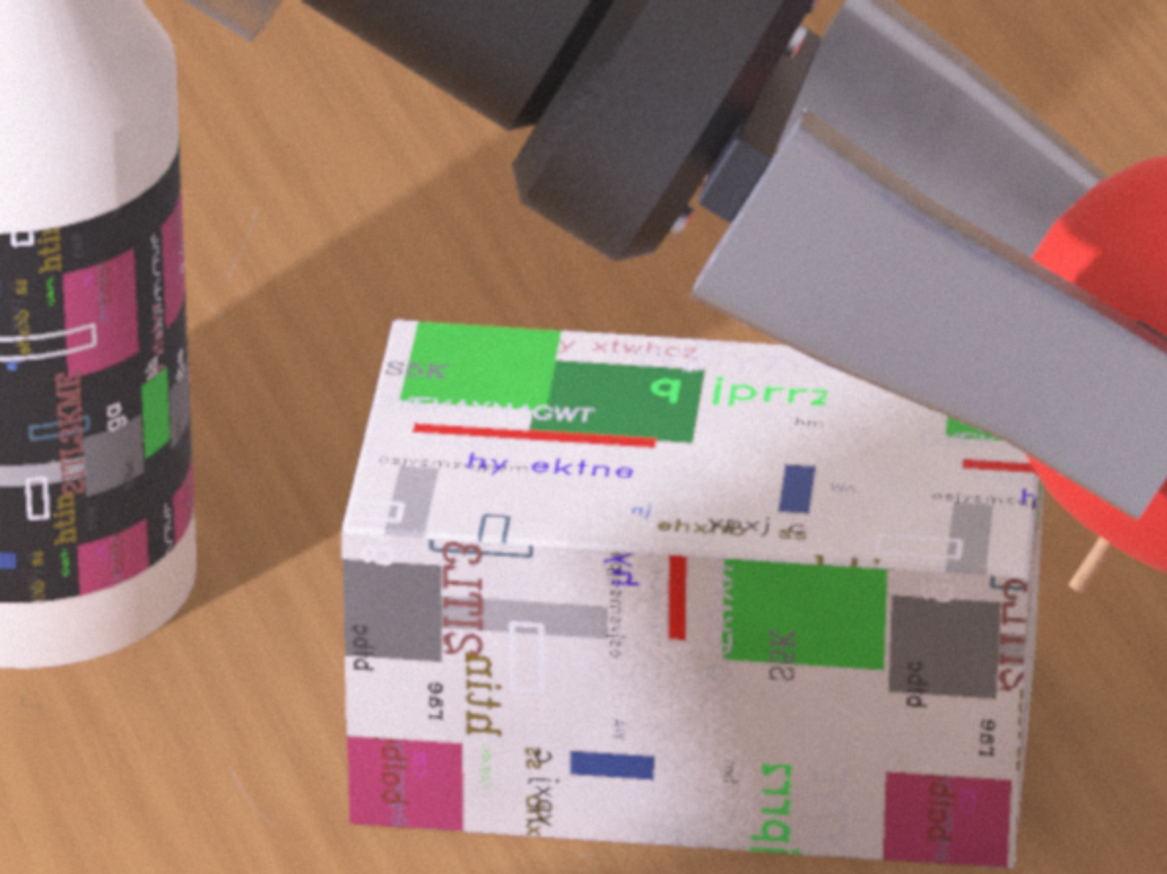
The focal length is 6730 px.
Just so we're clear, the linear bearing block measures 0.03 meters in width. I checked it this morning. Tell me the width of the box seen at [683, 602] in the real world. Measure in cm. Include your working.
Depth ≈ 120.1 cm
Edges: (343, 569), (1036, 616)
Apparent span = √((1036 - 343)² + (616 - 569)²) = 695 px
True span = depth × apparent span / focal length = 120.1 × 695 / 6730 = 12.4 cm
